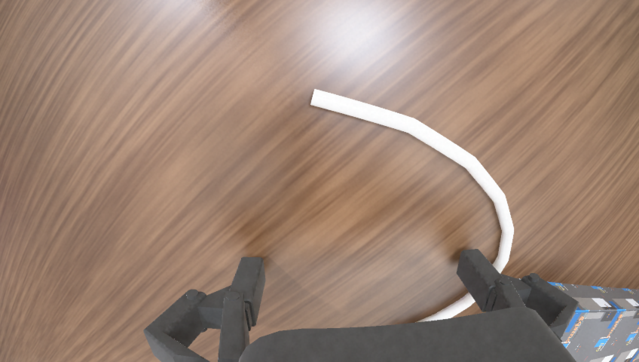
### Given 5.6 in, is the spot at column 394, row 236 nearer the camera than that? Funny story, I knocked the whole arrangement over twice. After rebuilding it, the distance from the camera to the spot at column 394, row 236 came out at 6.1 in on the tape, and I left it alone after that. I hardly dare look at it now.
No.

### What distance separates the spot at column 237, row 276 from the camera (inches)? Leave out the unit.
5.3

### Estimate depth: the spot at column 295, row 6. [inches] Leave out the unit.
4.9

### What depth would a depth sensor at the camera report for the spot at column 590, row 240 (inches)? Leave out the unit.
6.4

